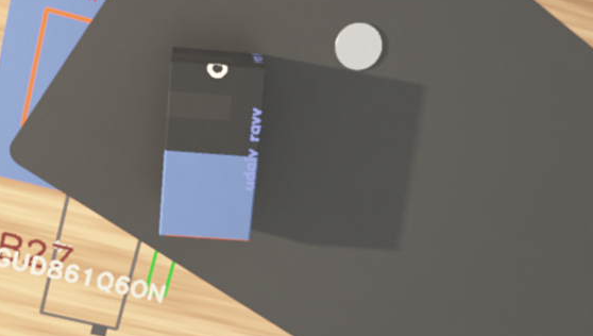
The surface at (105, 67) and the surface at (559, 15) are 24.1cm apart.
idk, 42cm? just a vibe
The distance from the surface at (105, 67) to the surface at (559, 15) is 24.1cm.
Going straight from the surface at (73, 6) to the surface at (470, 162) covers 23cm.
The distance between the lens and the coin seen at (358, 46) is 43.5cm.
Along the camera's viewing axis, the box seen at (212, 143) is 40.1cm out.
